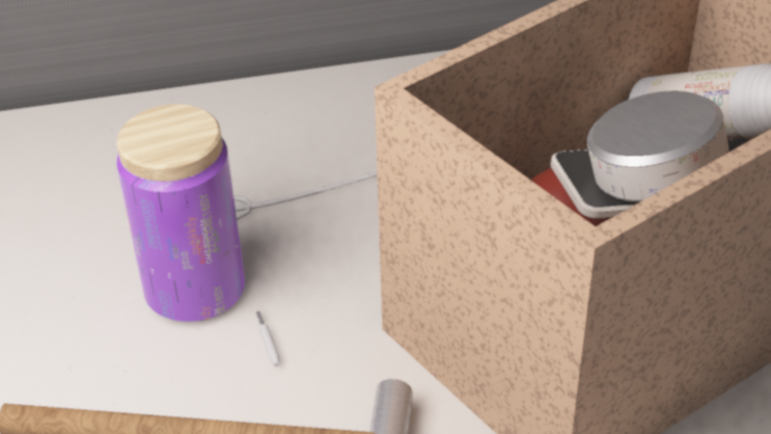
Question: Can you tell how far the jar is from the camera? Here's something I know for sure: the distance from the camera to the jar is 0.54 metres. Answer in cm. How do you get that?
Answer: Distance = 54.0 cm (given)
Answer: 54.0 cm
